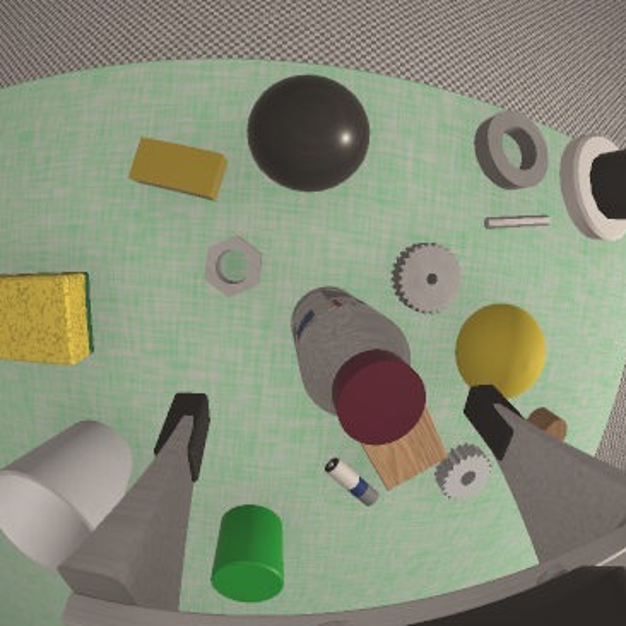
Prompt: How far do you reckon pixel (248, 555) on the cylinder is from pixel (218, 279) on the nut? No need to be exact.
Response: 7 in

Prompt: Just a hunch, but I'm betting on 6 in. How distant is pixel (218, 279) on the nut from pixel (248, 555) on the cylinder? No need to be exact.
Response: 7 in

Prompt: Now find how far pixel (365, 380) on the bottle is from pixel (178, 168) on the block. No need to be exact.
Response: 6 in

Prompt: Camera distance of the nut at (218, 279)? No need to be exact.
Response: 8 in

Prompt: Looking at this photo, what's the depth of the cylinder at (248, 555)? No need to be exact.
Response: 8 in

